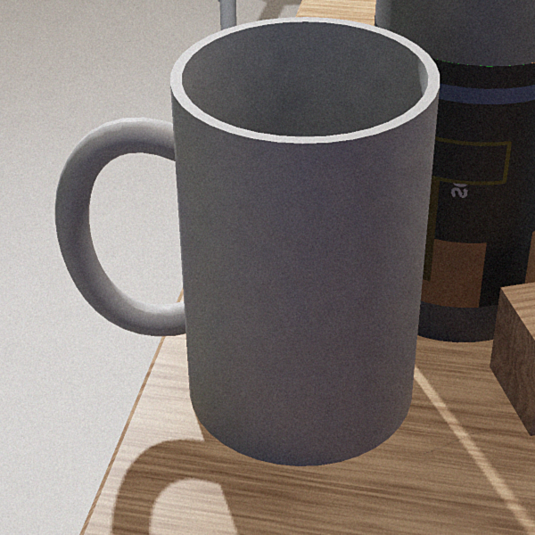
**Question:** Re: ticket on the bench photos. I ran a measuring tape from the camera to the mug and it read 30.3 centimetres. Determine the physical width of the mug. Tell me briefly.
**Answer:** 10.6 centimetres wide.

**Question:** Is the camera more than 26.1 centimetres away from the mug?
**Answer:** yes

